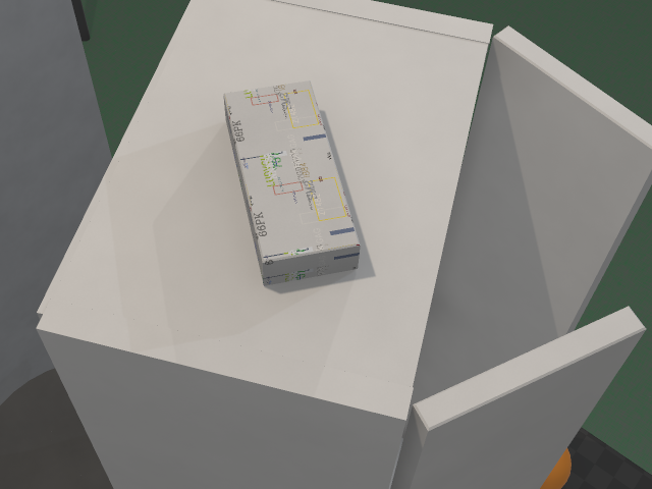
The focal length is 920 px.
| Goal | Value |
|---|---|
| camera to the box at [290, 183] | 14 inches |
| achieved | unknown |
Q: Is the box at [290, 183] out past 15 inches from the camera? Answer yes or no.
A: Yes.
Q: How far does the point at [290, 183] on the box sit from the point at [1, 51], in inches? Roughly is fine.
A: 32 inches.
